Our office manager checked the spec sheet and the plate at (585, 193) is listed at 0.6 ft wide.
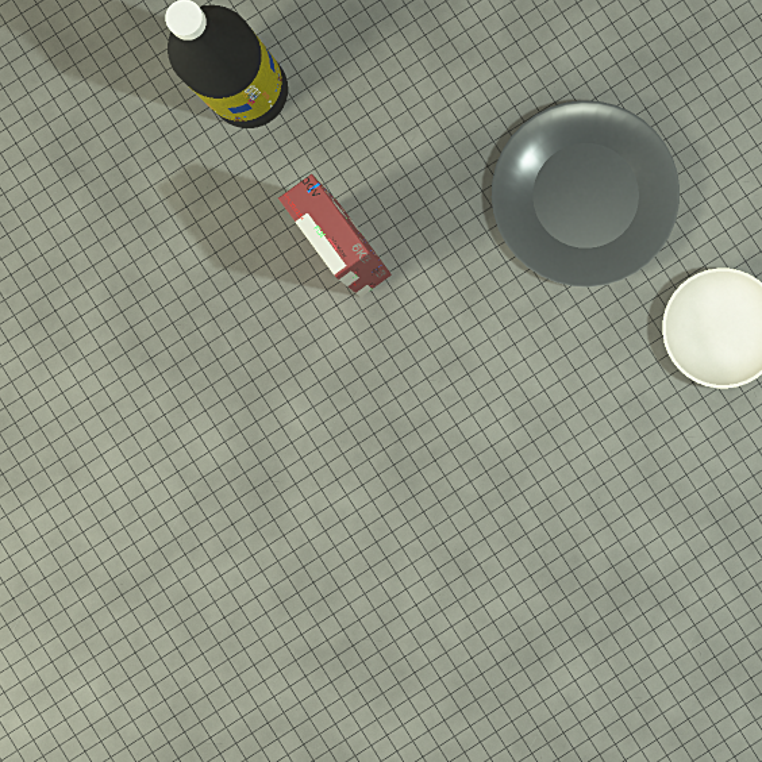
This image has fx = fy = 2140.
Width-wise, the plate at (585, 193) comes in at 0.6 ft.
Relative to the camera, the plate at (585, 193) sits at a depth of 6.9 ft.
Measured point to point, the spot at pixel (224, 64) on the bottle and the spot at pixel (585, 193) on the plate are 1.3 ft apart.
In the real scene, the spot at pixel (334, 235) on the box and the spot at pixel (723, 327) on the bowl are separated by 1.3 ft, point to point.
